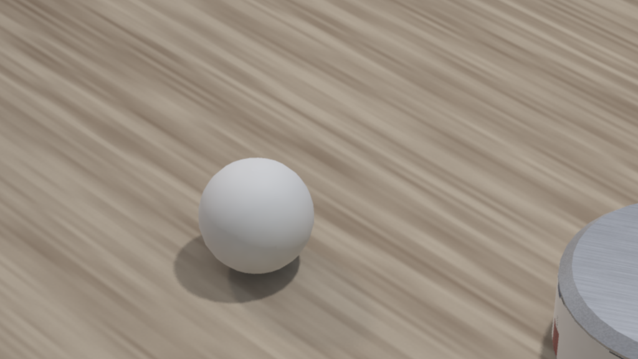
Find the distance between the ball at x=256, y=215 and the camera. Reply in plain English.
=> About 585 mm from the camera.
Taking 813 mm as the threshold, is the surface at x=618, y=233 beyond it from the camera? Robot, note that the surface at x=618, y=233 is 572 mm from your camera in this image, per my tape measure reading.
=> nope
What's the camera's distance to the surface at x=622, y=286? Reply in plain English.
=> It's 551 mm away.
